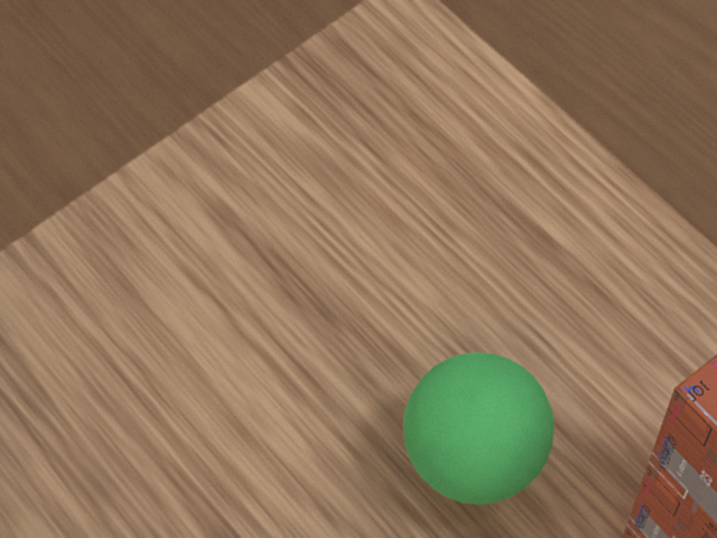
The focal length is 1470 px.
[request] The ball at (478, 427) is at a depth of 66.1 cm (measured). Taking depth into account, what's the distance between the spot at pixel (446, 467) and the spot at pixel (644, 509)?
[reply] 10 cm
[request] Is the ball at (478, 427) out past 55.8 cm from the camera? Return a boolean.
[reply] true
